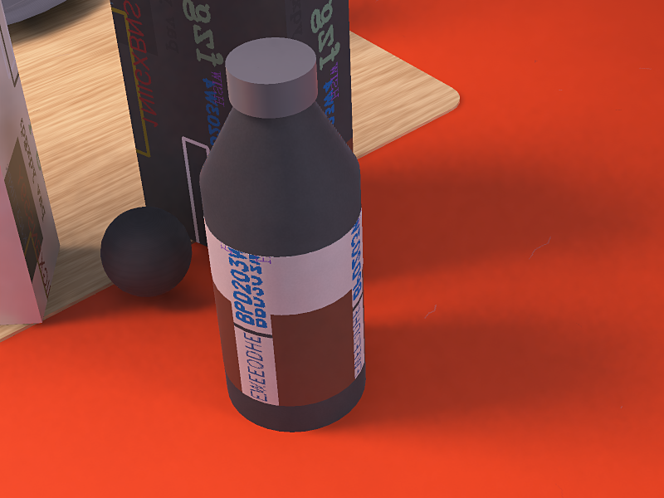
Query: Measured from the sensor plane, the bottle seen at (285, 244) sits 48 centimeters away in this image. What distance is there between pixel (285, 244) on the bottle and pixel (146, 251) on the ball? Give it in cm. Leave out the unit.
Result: 13.9
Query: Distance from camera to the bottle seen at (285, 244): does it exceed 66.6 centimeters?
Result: no
